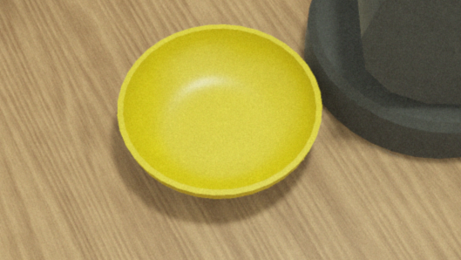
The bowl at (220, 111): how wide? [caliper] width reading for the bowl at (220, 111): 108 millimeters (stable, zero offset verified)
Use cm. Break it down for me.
Actual size = 10.8 cm (your figure)
Answer: 10.8 cm
